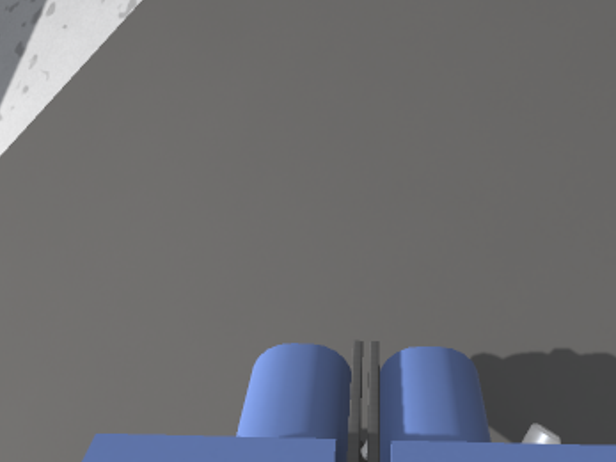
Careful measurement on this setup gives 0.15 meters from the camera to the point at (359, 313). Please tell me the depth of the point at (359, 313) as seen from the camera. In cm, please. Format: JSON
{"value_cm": 15}
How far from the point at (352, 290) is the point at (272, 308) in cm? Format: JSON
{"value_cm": 1.9}
